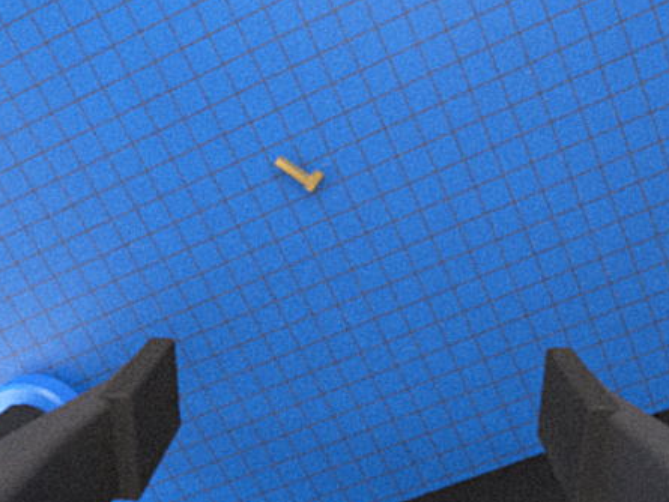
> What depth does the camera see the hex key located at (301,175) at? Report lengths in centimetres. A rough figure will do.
The distance from the camera to the hex key located at (301,175) is 42 cm.
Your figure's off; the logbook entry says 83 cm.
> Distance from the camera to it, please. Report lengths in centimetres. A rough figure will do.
The range from the camera to the hex key located at (301,175) is 83 cm.
